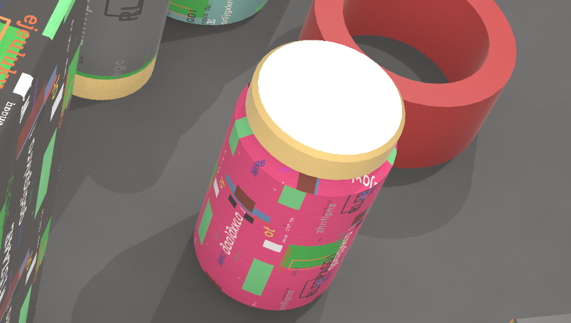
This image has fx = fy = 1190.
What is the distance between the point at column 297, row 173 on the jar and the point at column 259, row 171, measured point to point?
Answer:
0.6 in.
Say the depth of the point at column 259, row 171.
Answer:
17.7 in.
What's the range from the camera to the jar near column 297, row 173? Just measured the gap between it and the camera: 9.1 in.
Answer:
9.1 in.
